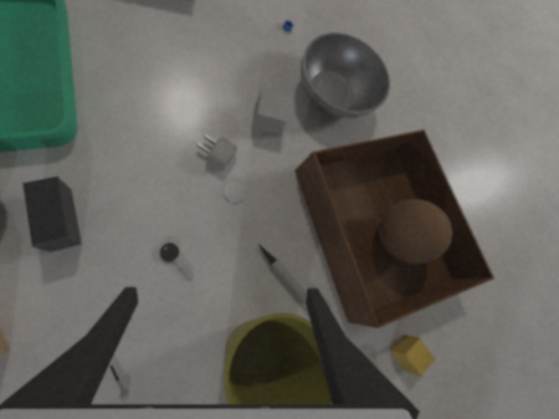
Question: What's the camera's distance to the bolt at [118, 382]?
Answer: 0.242 m.

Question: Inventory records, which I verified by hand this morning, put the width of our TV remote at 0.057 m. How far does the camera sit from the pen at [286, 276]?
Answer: 0.305 m.

